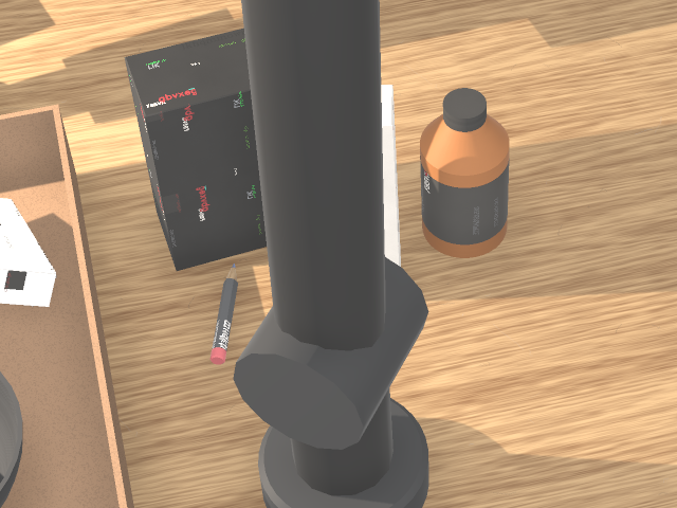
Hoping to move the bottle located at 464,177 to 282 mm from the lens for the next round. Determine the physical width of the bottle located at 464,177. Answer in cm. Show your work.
Distance ~ 118.6 cm
Endpoints: (421, 173), (508, 173)
Size in pixels = 508 - 421 = 87 px
Focal length ~ 1690 px
Actual size = distance * size in pixels / focal length = 118.6 * 87 / 1690 = 6.1 cm
